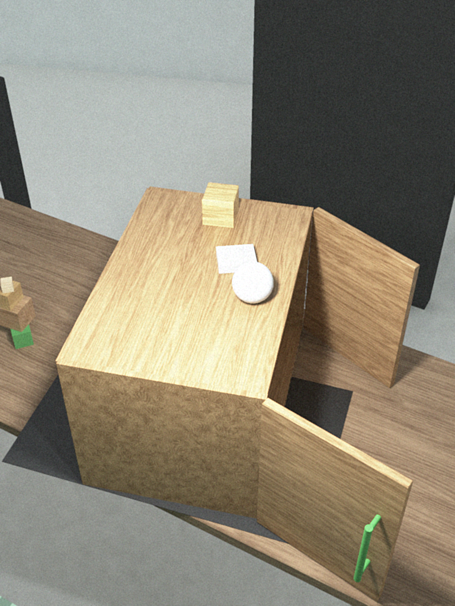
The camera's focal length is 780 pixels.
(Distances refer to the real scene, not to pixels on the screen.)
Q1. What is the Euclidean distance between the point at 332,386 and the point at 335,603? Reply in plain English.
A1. roughly 0.85 metres

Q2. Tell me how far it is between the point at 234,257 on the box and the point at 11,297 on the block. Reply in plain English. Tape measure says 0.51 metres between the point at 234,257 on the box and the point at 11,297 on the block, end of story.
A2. Using the given value, 0.51 metres.

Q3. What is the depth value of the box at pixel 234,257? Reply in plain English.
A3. Depth: 1.31 metres.

